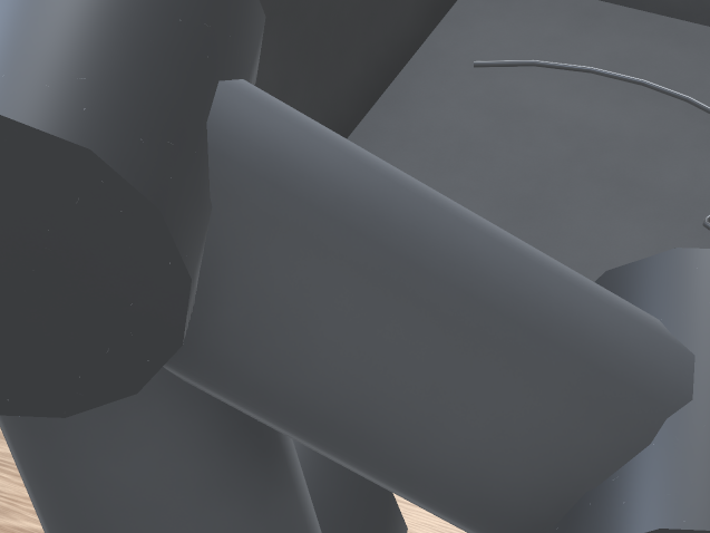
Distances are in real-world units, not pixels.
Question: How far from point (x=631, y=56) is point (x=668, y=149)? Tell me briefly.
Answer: ~8 cm

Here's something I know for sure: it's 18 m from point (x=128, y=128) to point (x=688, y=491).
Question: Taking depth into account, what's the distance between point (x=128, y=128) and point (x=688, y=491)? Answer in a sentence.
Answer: I think there's been a mix-up: it looks like 18 cm, not 18 m.

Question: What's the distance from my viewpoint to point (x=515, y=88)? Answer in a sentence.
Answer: It's 122 cm away.

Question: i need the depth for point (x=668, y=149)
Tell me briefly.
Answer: Around 118 cm.

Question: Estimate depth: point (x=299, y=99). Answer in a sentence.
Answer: I'd estimate 114 cm.

